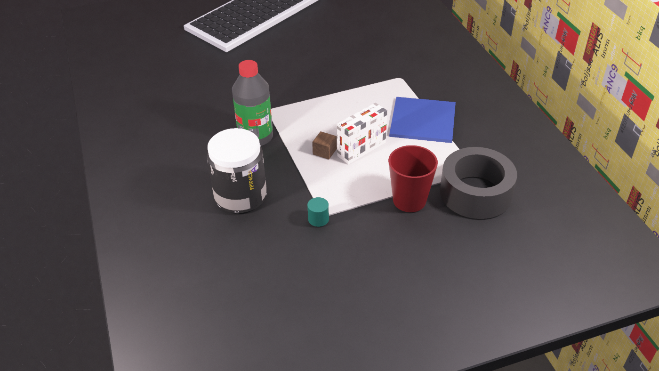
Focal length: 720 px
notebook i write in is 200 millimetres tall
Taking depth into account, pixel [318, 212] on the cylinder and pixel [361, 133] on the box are 173 millimetres apart.
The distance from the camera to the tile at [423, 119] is 1259 millimetres.
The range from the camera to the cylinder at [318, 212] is 1066 millimetres.
